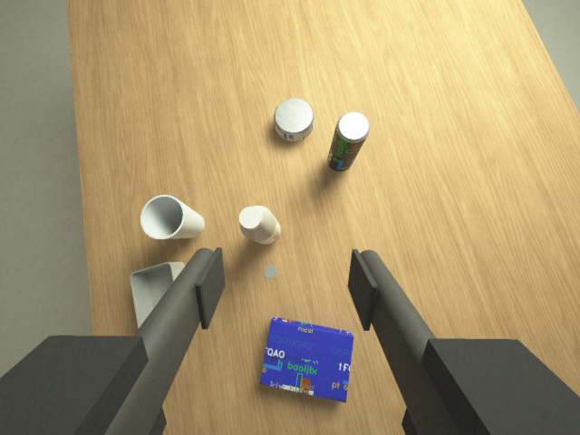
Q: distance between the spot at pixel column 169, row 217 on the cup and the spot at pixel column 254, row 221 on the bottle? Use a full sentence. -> Measured in 3D, the distance from the spot at pixel column 169, row 217 on the cup to the spot at pixel column 254, row 221 on the bottle is 0.228 m.
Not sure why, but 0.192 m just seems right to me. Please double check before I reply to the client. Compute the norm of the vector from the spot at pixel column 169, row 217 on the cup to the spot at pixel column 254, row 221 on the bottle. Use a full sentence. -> The 3D distance between the spot at pixel column 169, row 217 on the cup and the spot at pixel column 254, row 221 on the bottle comes to 0.228 m.
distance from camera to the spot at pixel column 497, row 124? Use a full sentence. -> The spot at pixel column 497, row 124 is at a depth of 0.491 m.
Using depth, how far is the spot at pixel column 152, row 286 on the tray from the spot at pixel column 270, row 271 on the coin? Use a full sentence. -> In the real scene, the spot at pixel column 152, row 286 on the tray and the spot at pixel column 270, row 271 on the coin are separated by 0.239 m, point to point.
